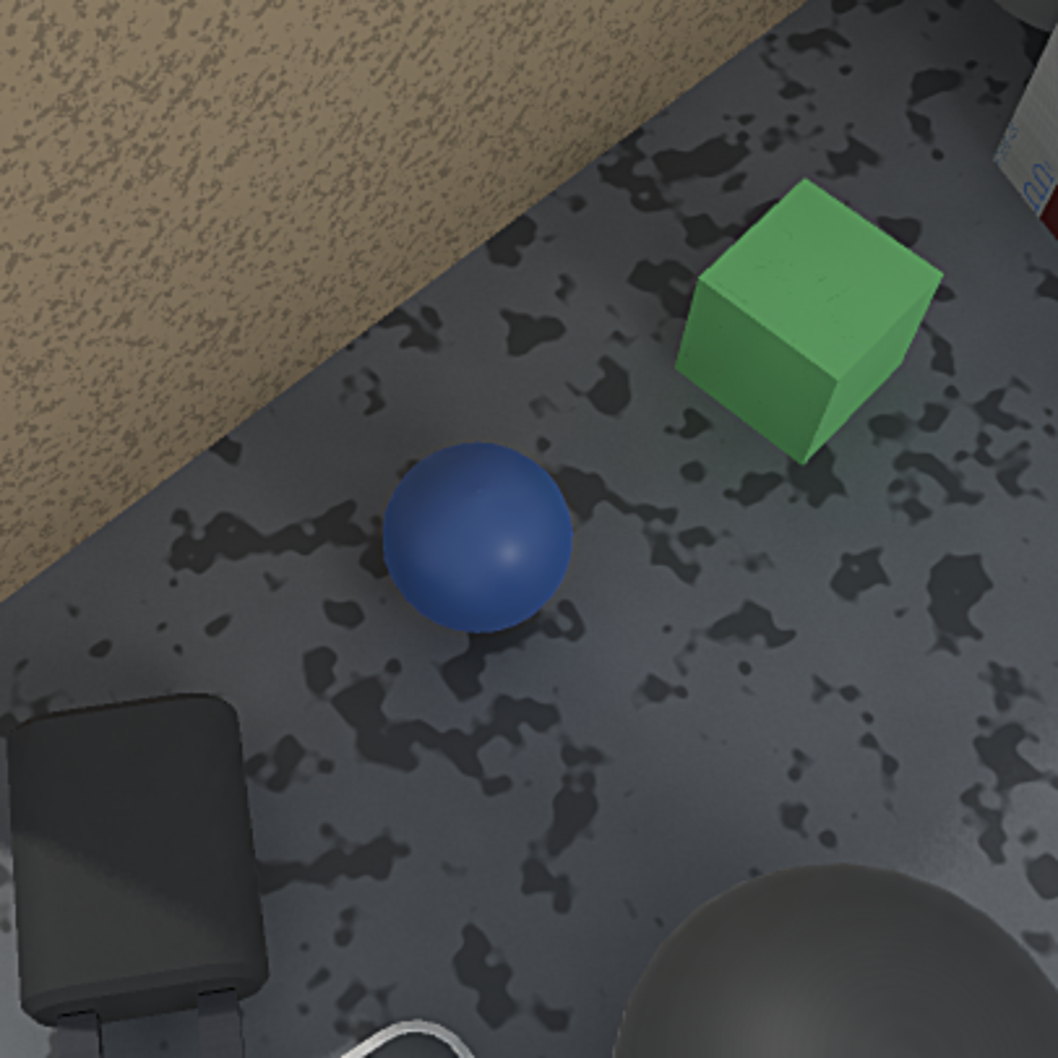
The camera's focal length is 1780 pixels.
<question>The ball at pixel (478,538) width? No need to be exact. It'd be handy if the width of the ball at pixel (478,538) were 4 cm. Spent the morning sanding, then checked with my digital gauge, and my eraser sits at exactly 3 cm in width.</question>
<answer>3 cm.</answer>
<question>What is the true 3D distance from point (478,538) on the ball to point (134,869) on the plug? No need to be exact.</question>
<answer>8 cm.</answer>
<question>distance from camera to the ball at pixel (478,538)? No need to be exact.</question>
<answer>30 cm.</answer>
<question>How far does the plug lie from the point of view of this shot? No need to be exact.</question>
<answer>28 cm.</answer>
